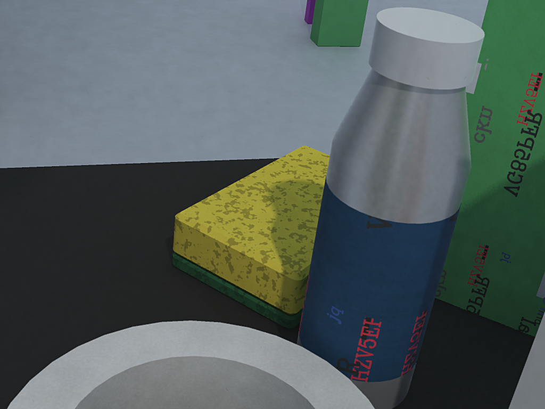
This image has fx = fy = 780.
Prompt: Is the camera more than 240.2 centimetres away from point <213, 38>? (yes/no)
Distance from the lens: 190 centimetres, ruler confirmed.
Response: No.

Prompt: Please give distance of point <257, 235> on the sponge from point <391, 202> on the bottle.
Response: 6.7 centimetres.

